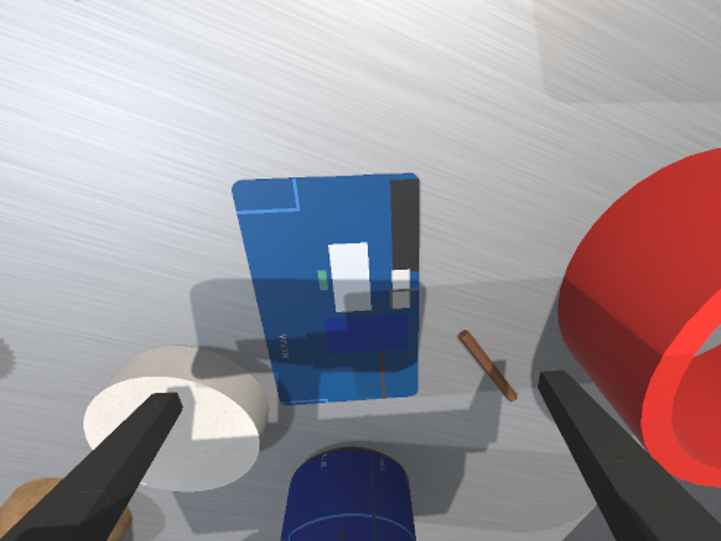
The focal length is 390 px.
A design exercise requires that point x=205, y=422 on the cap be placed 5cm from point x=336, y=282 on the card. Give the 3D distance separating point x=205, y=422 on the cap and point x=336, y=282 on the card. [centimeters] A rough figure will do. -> 7cm
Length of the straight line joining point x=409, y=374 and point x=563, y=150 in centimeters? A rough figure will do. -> 9cm
